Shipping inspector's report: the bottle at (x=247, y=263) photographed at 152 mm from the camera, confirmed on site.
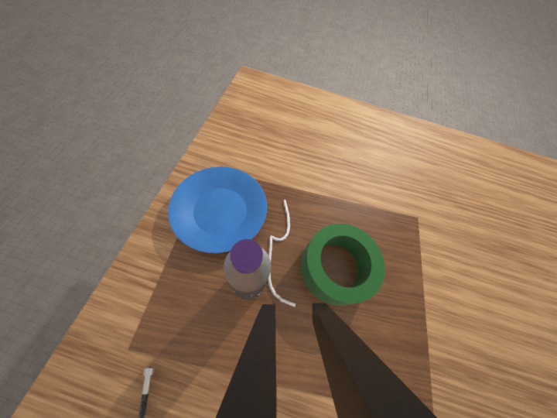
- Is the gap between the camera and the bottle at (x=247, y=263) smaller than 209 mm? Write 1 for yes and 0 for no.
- 1
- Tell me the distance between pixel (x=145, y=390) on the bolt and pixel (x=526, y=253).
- ~483 mm.
